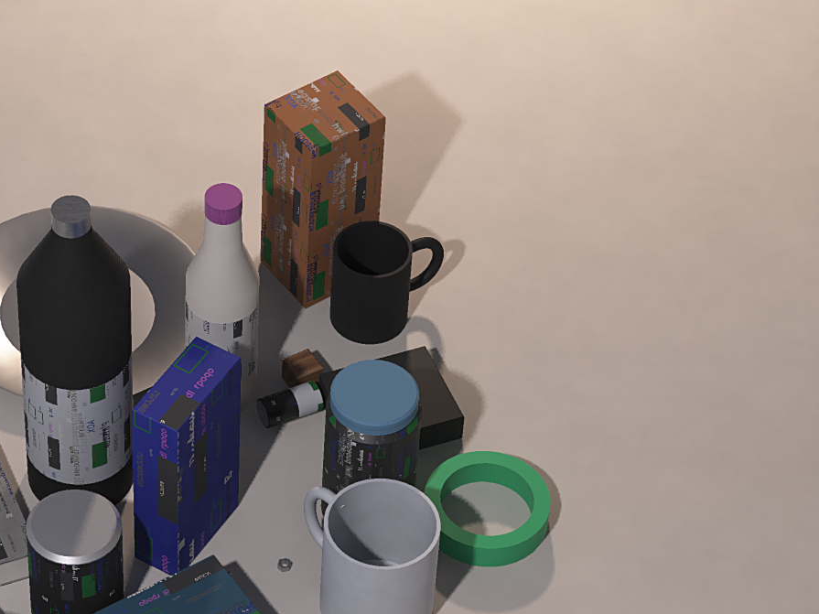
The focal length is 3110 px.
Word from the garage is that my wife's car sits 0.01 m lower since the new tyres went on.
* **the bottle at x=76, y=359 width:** 0.09 m
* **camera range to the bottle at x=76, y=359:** 2.4 m
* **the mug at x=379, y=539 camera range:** 2.49 m
